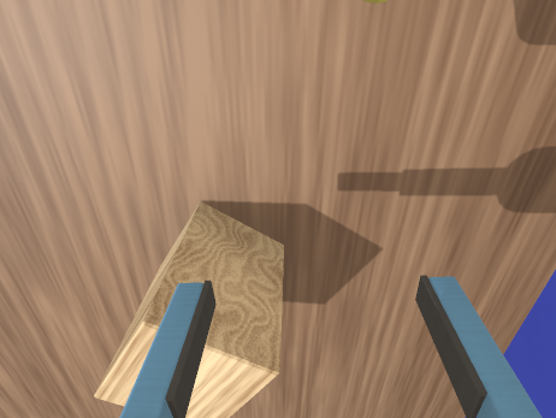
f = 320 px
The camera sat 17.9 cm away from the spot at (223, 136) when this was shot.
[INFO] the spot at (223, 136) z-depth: 17.9 cm.
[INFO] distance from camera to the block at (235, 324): 15 cm.
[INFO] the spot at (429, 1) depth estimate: 13.8 cm.
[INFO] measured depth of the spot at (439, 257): 22.1 cm.
